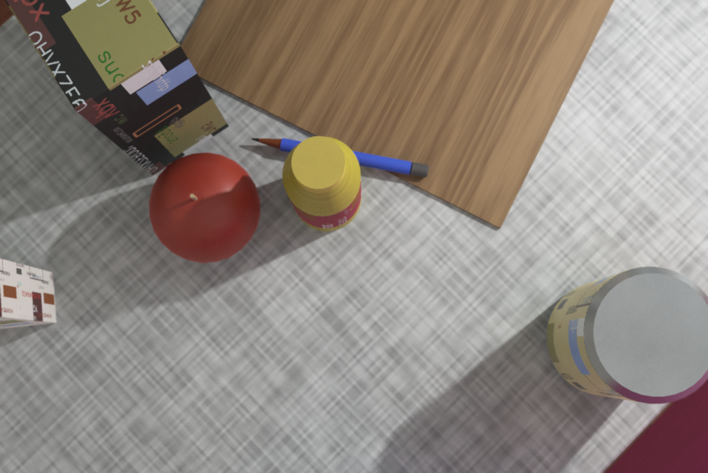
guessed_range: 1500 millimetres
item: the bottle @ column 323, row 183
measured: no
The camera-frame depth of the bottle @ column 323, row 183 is 490 millimetres.
